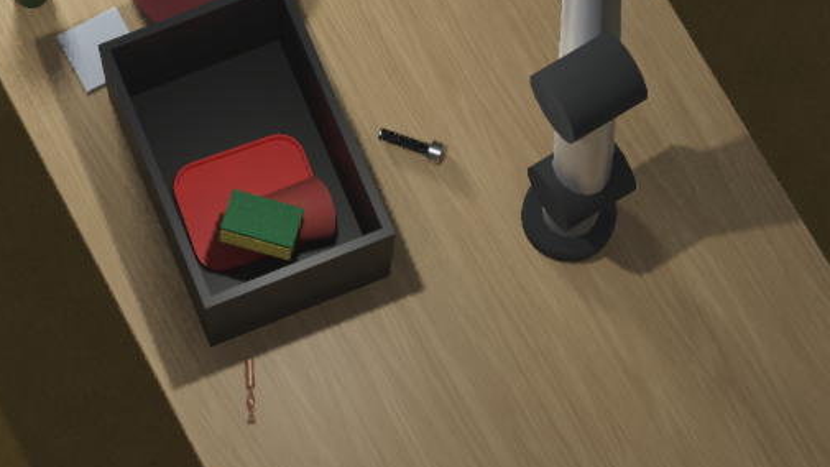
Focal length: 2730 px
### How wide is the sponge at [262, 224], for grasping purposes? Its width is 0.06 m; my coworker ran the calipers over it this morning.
0.06 m

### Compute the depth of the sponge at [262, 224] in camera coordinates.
3.13 m

